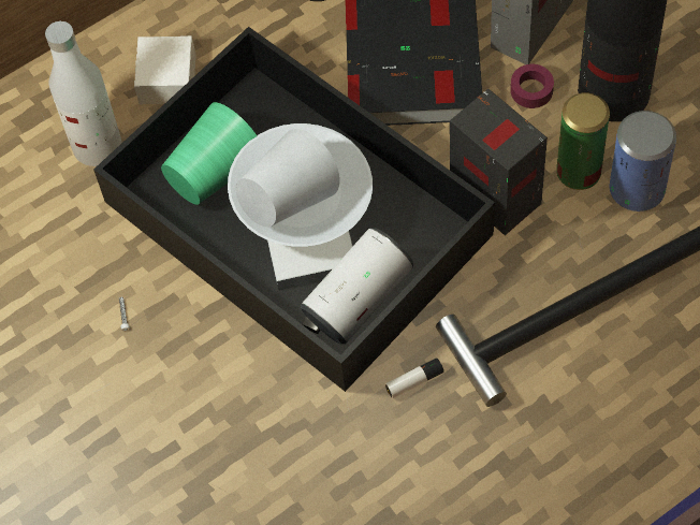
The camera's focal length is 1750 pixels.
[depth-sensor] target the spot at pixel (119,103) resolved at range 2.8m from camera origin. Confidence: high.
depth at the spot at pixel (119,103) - 2.8m.
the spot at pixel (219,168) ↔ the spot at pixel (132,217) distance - 0.16m.
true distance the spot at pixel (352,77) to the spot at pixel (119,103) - 0.38m.
